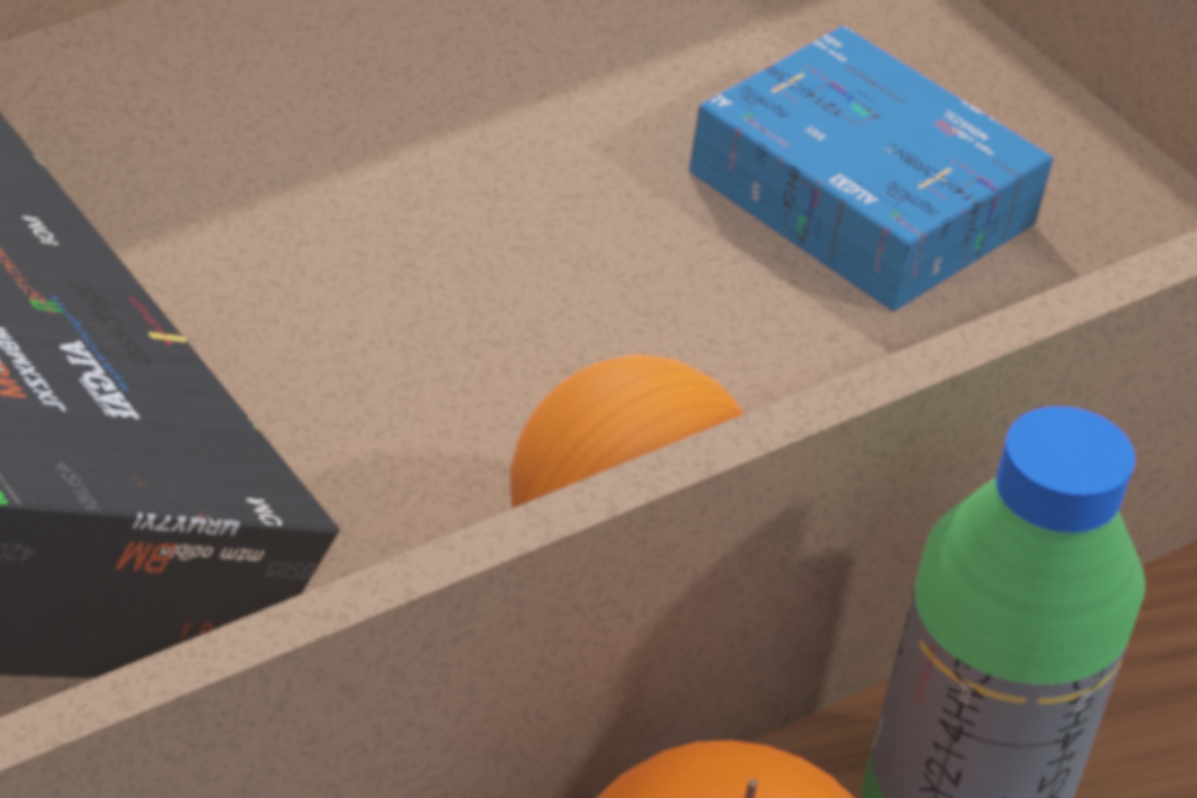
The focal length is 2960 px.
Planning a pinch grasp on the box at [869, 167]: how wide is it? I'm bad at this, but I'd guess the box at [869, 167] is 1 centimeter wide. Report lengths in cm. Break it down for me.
Distance from the camera ≈ 95.8 cm
Edge pixels: (735, 85), (995, 248)
Size in the image = √((995 − 735)² + (248 − 85)²) = 307 px
True size = distance from the camera × size in the image ÷ focal length = 95.8 × 307 ÷ 2960 = 9.9 cm
